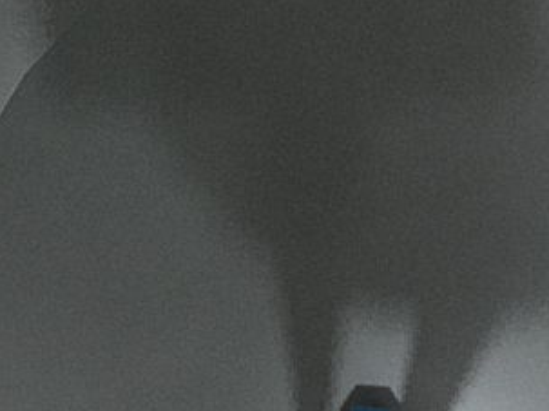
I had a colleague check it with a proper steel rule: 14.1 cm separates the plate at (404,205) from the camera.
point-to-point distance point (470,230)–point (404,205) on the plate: 1.2 cm
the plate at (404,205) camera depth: 14.1 cm
